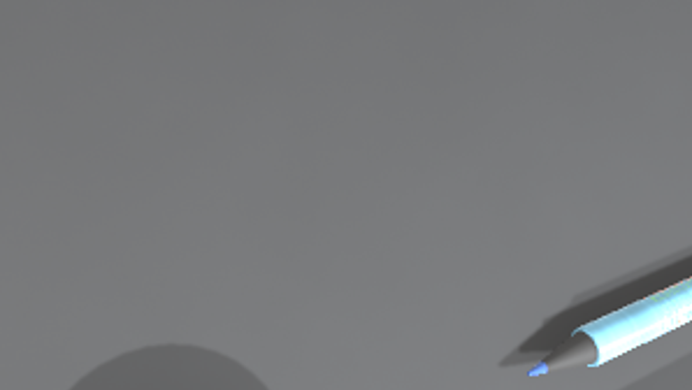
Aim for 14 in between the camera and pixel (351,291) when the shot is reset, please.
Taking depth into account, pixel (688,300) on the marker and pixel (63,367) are 7 in apart.
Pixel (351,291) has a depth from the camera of 11 in.
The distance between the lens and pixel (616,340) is 12 in.
